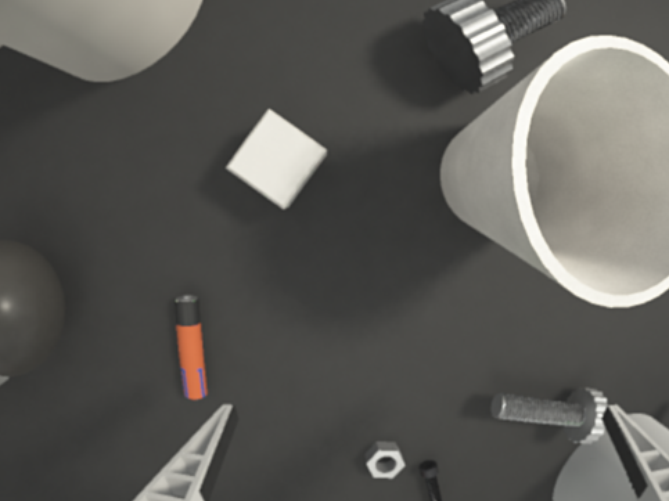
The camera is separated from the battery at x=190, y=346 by 17 cm.
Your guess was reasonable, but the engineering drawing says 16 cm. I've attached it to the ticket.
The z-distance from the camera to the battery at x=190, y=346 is 16 cm.
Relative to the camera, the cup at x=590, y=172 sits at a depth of 13 cm.
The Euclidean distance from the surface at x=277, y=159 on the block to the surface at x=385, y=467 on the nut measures 14 cm.
